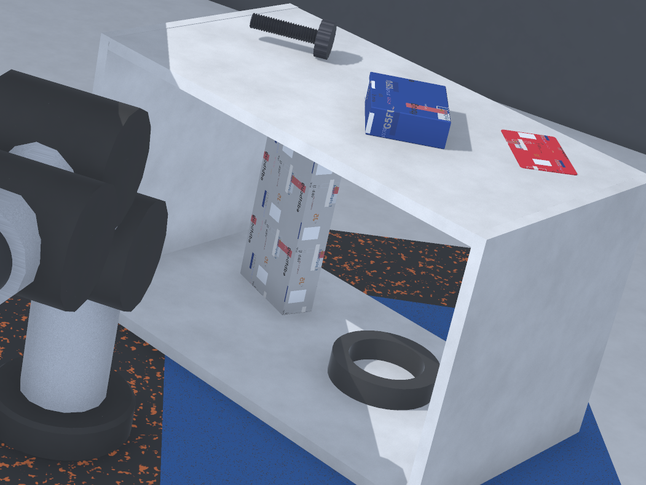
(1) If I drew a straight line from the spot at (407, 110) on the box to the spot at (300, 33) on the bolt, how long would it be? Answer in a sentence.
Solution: It comes to 0.2 metres.
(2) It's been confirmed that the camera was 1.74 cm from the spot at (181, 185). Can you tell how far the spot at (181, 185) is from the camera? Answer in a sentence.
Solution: Roughly 1.74 metres. The 1.74 cm figure must have the wrong number or unit.
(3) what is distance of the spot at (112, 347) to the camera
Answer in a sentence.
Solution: Its depth is about 1.43 metres.
